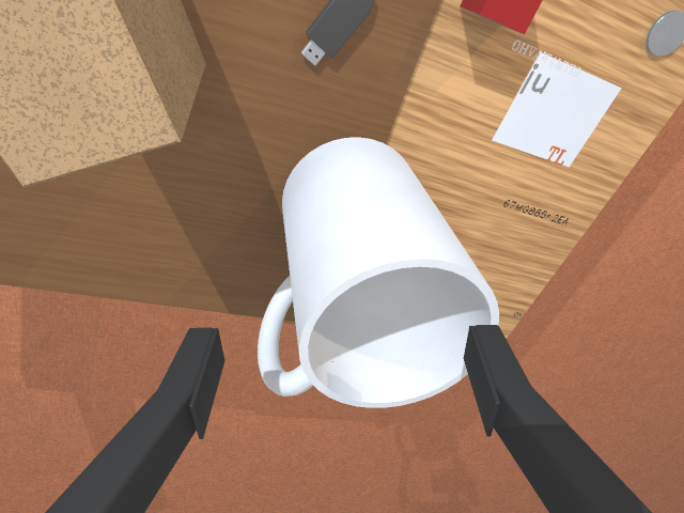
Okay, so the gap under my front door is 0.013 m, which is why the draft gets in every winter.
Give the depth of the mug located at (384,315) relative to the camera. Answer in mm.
219
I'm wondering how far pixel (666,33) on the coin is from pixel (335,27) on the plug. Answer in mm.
158
